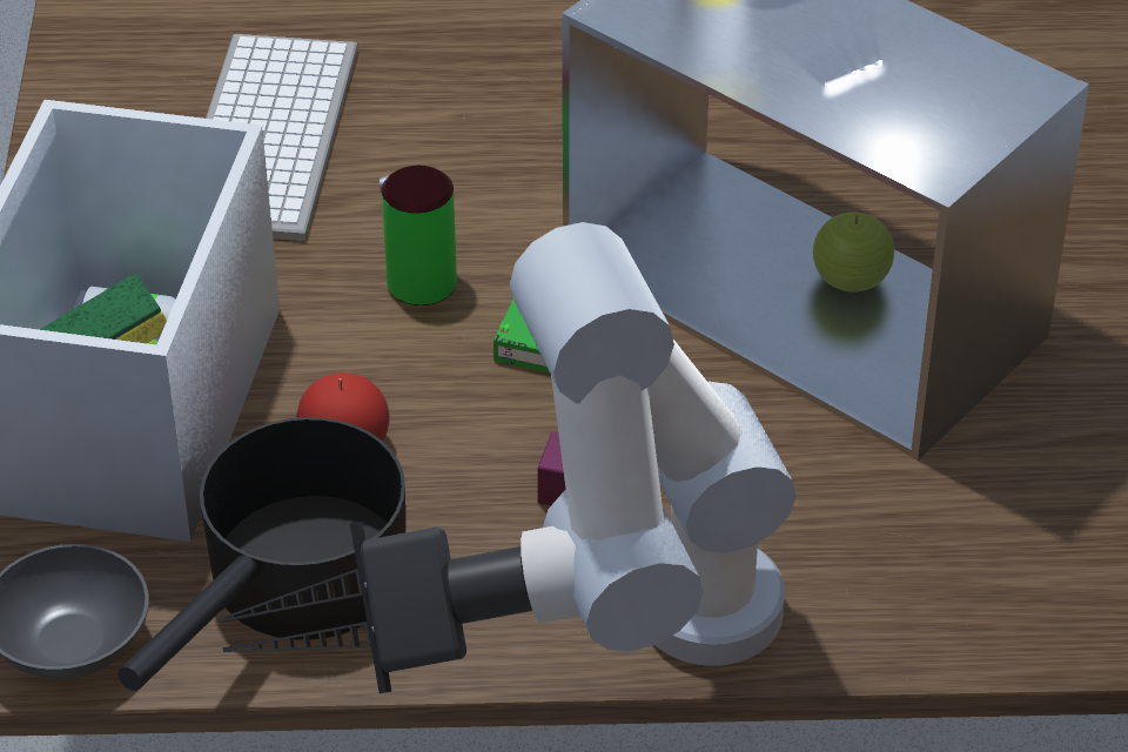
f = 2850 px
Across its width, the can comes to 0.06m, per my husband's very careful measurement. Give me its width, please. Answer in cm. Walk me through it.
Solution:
Real size = 6.0 cm (from the question)
Answer: 6.0 cm
